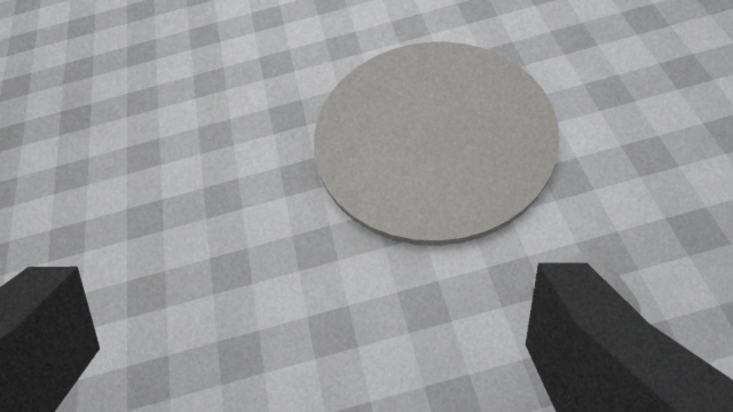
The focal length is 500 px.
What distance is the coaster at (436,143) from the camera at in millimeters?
177
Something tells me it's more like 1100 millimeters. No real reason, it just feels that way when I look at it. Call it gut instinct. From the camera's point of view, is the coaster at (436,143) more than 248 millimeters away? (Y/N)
N
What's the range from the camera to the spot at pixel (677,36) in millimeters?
192
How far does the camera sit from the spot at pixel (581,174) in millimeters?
169
